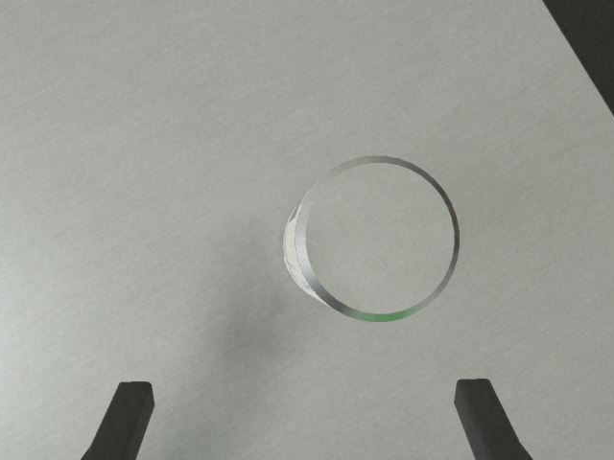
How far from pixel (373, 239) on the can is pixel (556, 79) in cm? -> 21.8 centimeters.
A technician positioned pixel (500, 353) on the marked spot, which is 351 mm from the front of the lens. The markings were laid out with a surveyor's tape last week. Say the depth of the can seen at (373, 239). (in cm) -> 23.4 centimeters.
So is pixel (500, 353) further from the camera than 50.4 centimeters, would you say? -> No.
